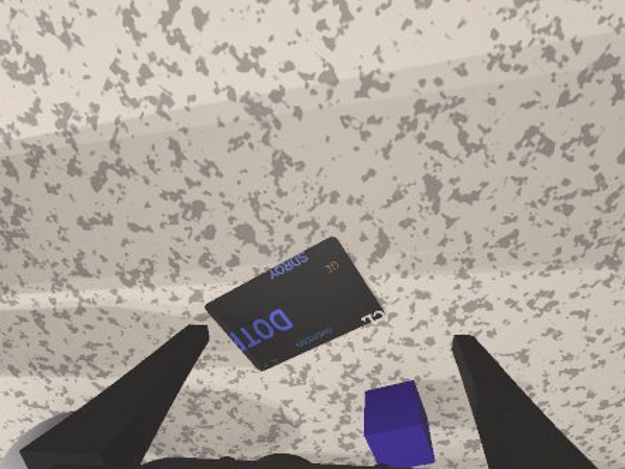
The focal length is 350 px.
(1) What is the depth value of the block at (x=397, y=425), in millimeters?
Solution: 177 mm
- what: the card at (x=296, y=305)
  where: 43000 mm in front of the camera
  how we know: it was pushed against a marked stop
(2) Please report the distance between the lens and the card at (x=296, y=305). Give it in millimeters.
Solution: That 43000 mm doesn't fit this picture. I'd estimate 192 mm.
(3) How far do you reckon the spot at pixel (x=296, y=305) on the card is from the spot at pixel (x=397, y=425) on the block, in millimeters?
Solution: 83 mm
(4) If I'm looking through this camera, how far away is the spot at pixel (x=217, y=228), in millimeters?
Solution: 183 mm
